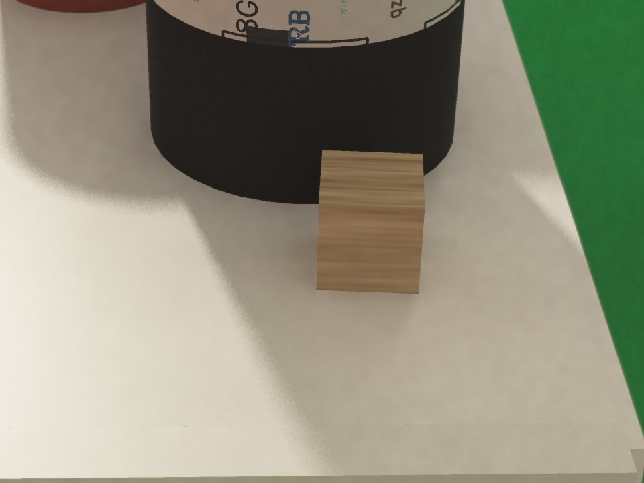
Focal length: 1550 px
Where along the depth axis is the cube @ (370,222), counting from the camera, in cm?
31.8
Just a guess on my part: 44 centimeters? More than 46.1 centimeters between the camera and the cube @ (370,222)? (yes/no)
No.
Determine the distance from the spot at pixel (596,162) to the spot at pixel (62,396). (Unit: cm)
68.2
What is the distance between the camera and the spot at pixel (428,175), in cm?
36.9
